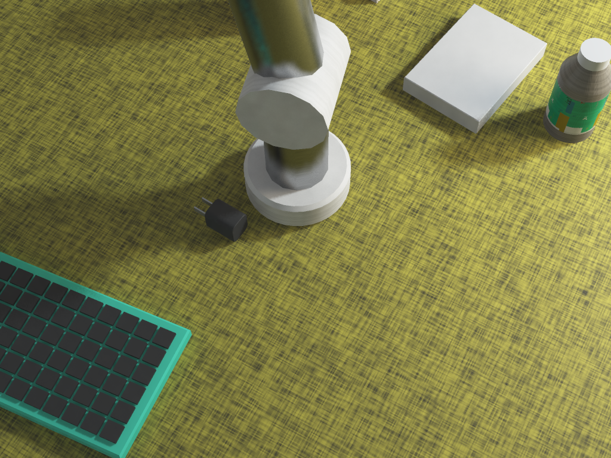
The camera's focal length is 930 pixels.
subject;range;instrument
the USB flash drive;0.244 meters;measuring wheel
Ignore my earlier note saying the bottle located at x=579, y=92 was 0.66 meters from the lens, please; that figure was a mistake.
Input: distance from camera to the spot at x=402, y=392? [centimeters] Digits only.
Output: 83.5
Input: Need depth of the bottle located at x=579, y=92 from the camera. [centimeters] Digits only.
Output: 89.9
